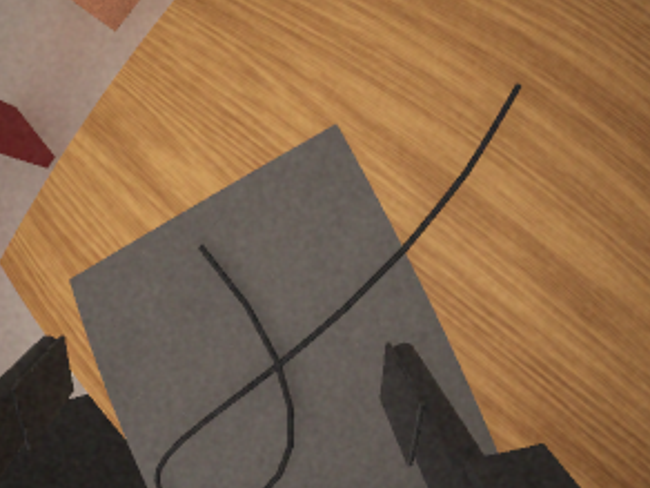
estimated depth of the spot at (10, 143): 109.6 centimetres
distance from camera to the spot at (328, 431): 28.1 centimetres
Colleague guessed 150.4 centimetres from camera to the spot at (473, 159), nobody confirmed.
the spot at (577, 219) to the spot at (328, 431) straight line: 20.4 centimetres
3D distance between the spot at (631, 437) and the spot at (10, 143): 147.9 centimetres
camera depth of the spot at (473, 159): 26.8 centimetres
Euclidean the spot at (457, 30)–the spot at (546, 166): 10.9 centimetres
